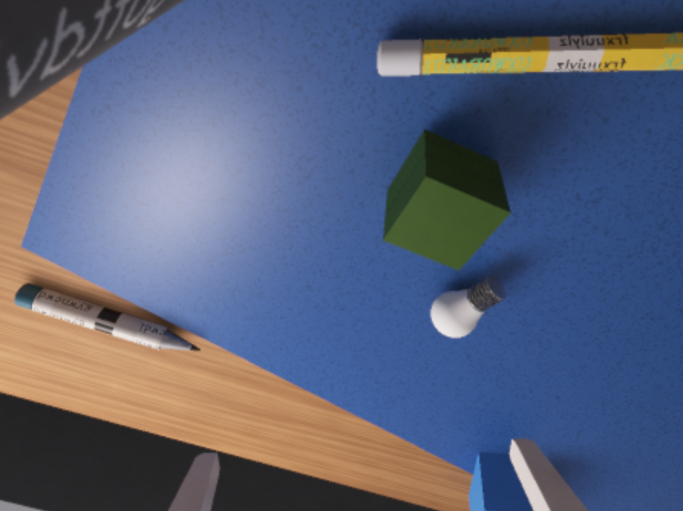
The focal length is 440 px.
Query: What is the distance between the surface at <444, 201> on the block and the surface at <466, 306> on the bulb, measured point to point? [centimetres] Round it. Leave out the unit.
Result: 7
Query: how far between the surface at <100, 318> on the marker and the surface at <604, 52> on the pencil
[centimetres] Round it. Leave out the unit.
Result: 27
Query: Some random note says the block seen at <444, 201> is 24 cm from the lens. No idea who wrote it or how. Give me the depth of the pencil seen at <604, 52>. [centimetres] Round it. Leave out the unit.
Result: 12
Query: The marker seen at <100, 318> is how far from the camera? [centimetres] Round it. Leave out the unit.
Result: 25
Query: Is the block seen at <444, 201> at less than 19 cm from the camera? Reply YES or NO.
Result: YES
